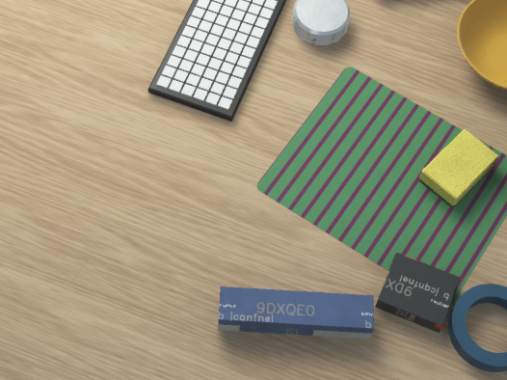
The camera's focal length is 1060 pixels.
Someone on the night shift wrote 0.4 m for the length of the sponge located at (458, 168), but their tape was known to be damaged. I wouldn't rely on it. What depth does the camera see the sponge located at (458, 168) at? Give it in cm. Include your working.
Real span ≈ 9.9 cm
Edge pixels: (434, 192), (482, 144)
Span in pixels = √((482 − 434)² + (192 − 144)²) = 68 px
Depth = focal length × real span ÷ span in pixels = 1060 × 9.9 ÷ 68 = 154.3 cm
